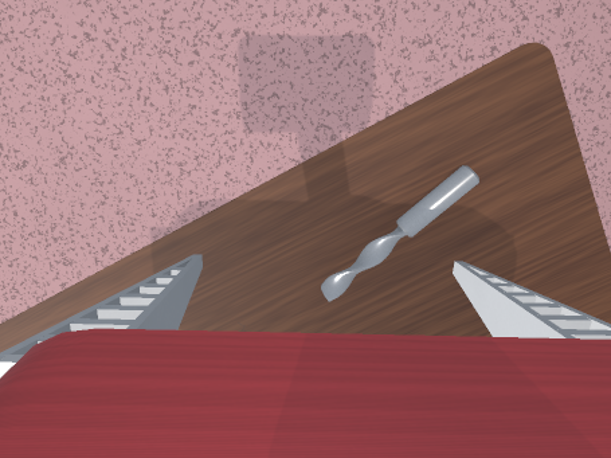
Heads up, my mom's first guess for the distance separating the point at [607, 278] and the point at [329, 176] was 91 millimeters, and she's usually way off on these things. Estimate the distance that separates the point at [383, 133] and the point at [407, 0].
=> I get 56 millimeters.
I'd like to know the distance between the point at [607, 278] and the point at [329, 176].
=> Straight line: 164 millimeters.
